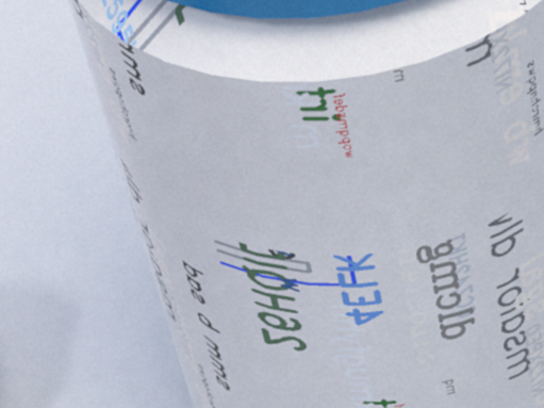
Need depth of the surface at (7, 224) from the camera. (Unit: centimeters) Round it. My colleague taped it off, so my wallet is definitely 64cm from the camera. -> Looks like 38cm.
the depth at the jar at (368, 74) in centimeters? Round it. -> Estimated at 23cm.
